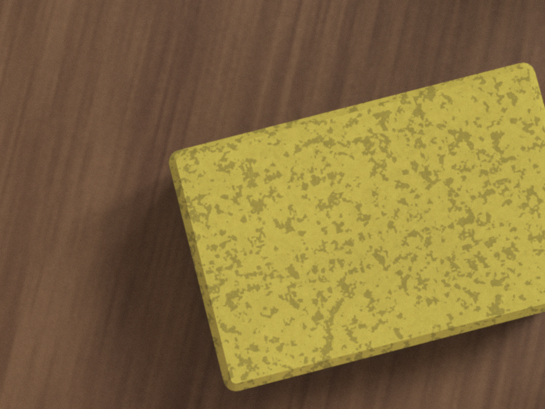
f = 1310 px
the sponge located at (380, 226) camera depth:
13 inches
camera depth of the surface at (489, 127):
13 inches
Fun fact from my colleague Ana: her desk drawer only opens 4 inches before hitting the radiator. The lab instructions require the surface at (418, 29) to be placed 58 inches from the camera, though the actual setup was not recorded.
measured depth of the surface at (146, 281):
14 inches
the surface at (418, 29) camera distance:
15 inches
